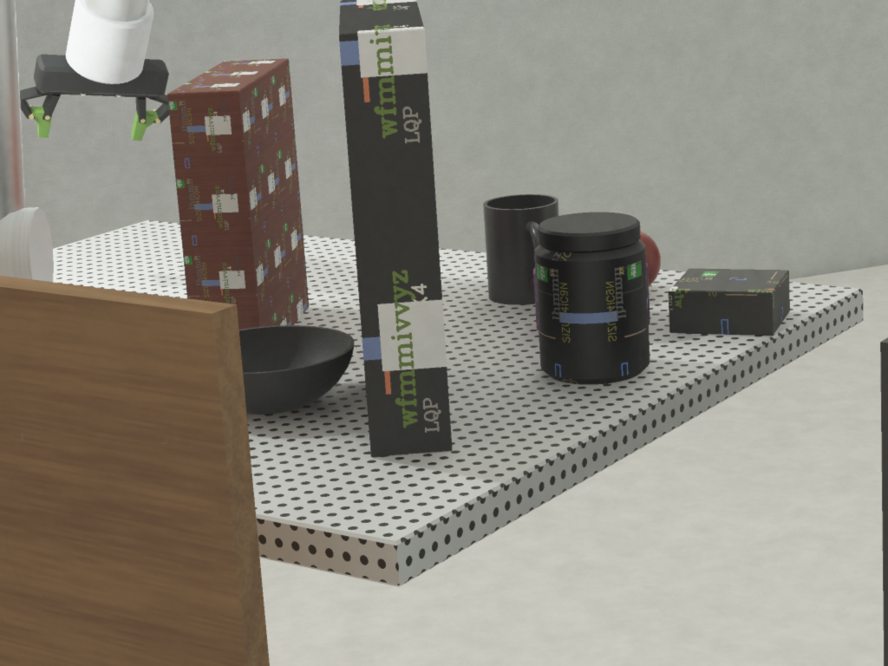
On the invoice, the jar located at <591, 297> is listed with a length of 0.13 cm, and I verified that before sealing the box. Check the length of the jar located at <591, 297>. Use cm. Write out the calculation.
0.13 cm can't be right, so I'll go by the picture.
Depth ≈ 159.9 cm
Endpoints: (588, 213), (597, 383)
Span in pixels = sqrt((597 - 588)^2 + (383 - 213)^2) = 170 px
Focal length ≈ 2140 px
True span = depth * span in pixels / focal length = 159.9 * 170 / 2140 = 12.7 cm
